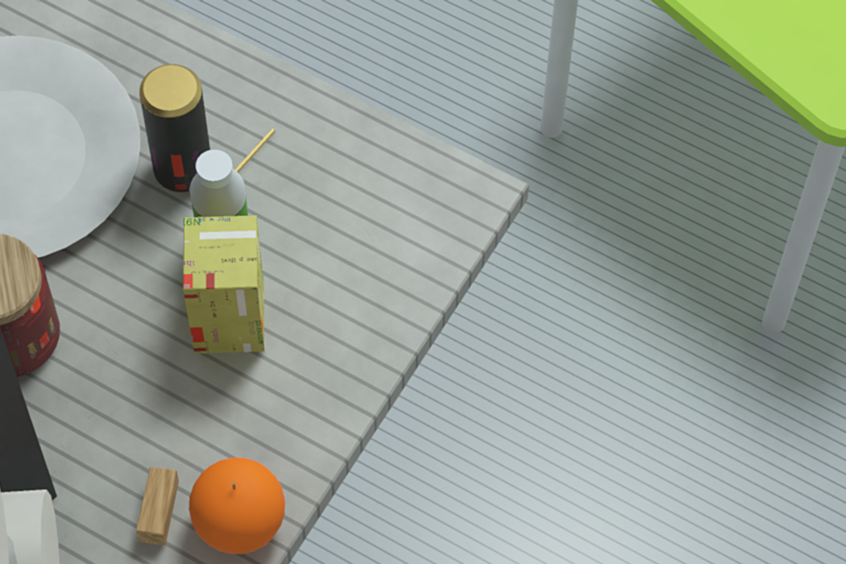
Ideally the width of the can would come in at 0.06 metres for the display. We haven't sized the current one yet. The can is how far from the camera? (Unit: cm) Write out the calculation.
True size ≈ 5.1 cm
Endpoints: (146, 132), (206, 124)
Size in pixels = √((206 − 146)² + (132 − 124)²) = 61 px
Focal length ≈ 2280 px
Distance = focal length × true size ÷ size in pixels = 2280 × 5.1 ÷ 61 = 190.6 cm
